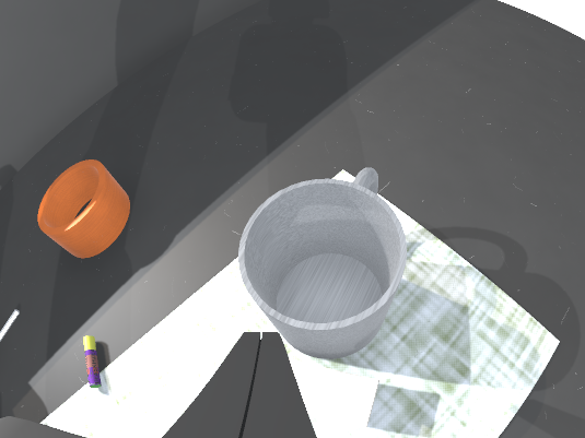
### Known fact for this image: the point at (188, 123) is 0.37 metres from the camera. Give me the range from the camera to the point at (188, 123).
0.37 metres

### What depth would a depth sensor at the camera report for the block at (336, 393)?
0.17 metres

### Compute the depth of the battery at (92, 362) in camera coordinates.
0.215 metres

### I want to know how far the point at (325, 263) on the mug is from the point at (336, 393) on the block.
0.098 metres

